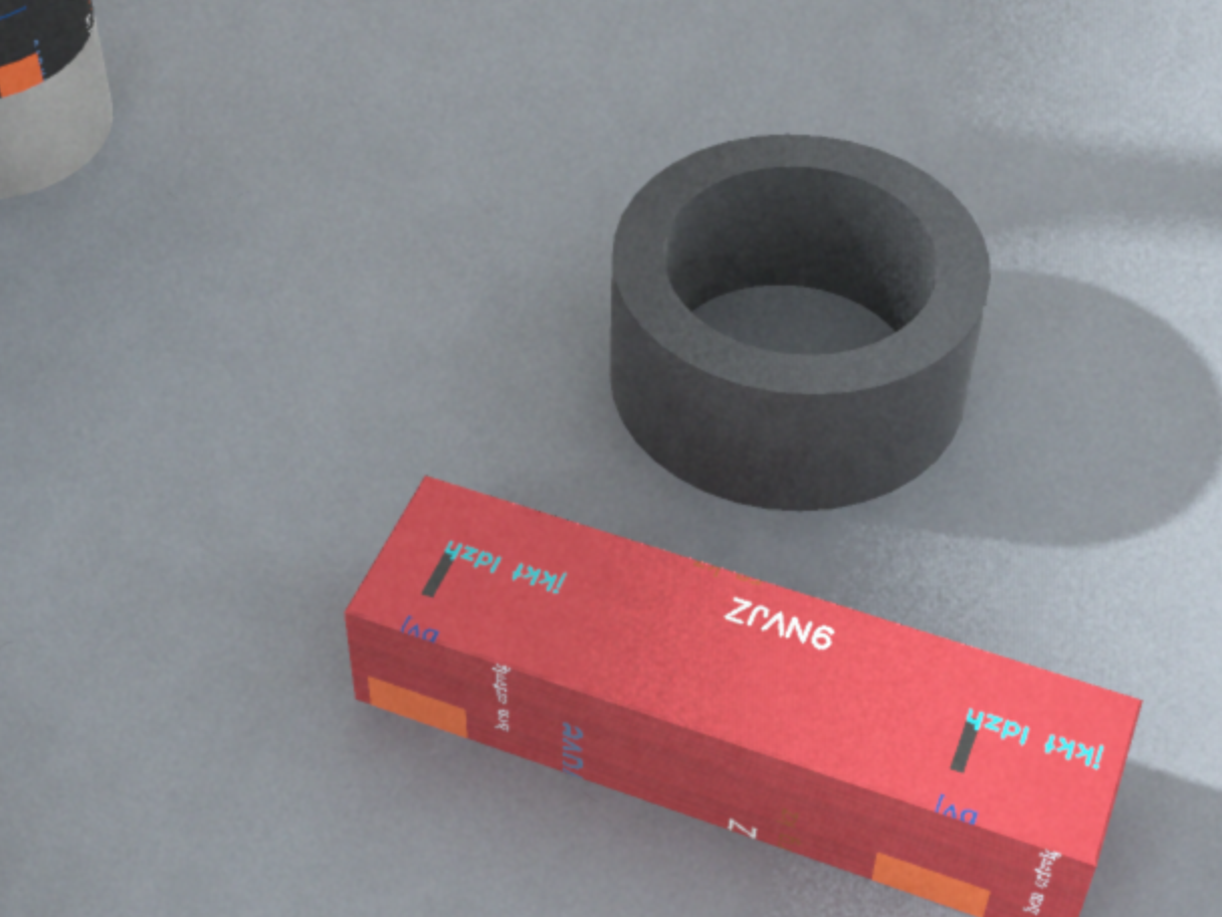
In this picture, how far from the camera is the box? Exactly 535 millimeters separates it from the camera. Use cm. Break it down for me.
Distance ~ 53.5 cm (your figure)
There's nothing to calculate: the depth is 53.5 cm.
